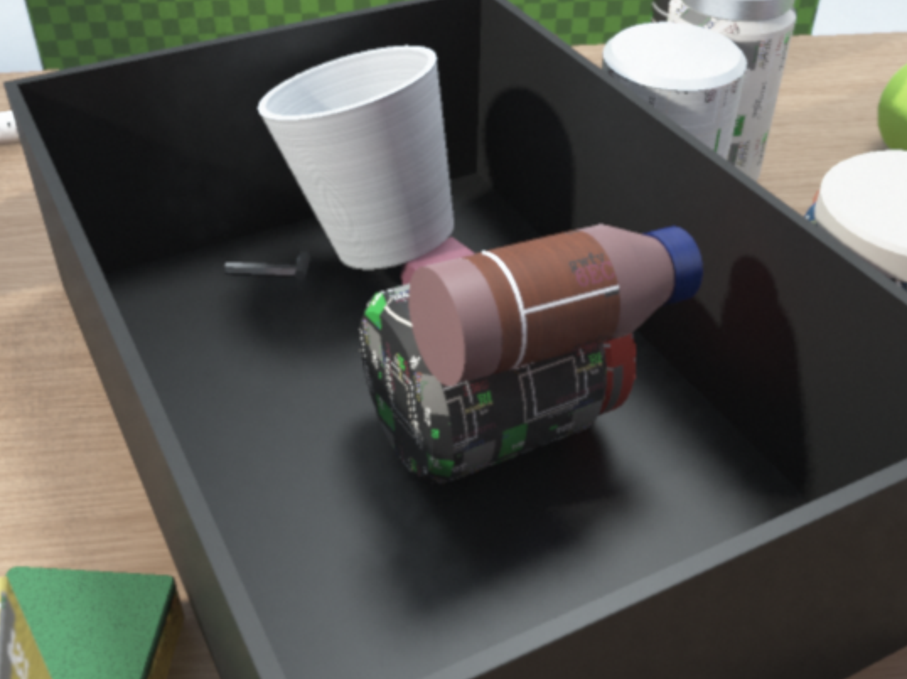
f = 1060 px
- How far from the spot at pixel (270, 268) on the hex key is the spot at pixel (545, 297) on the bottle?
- 0.238 m.
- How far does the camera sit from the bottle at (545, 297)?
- 0.38 m.
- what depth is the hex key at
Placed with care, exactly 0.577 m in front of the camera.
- 0.577 m.
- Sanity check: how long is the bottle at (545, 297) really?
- 0.116 m.
